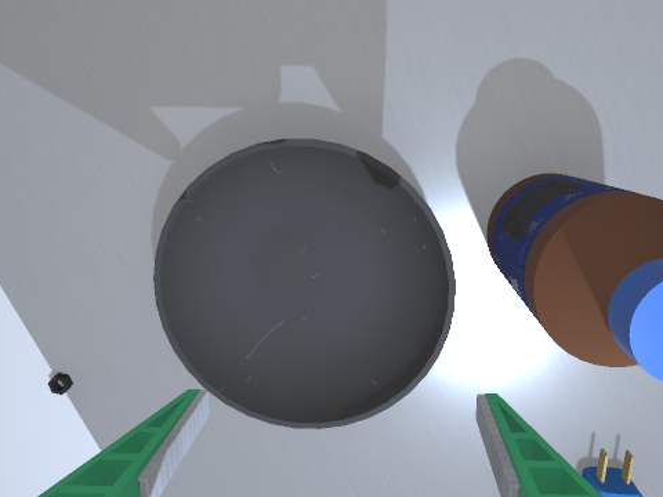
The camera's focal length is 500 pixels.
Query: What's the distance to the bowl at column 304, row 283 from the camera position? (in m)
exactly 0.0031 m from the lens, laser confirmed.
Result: Roughly 0.252 m. The 0.0031 m figure must have the wrong number or unit.
